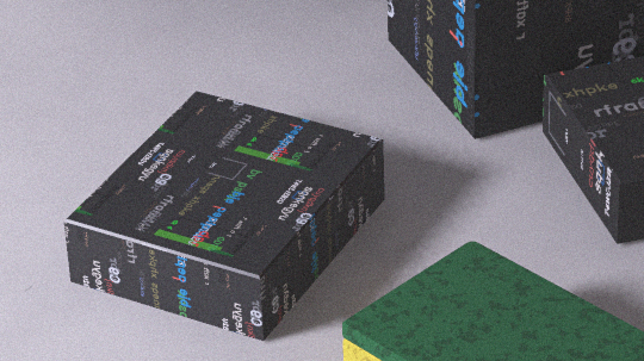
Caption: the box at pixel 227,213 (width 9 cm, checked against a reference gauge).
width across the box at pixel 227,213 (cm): 9
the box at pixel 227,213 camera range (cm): 89
